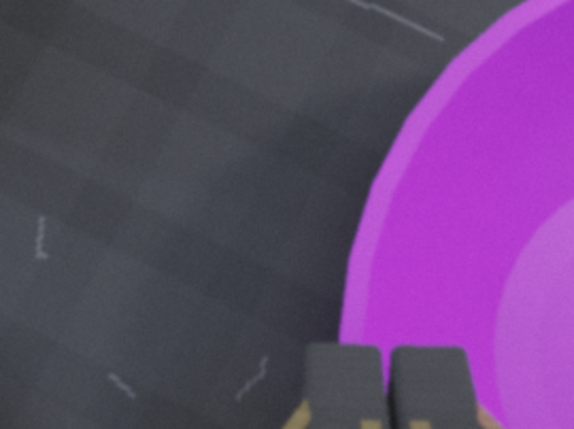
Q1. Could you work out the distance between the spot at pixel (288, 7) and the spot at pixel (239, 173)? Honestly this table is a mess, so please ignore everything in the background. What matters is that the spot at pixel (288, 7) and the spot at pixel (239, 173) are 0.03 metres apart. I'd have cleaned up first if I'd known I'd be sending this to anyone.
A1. The distance from the spot at pixel (288, 7) to the spot at pixel (239, 173) is 0.03 metres.

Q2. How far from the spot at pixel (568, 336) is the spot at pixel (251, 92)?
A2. A string stretched from the spot at pixel (251, 92) to the spot at pixel (568, 336) would measure 0.065 metres.

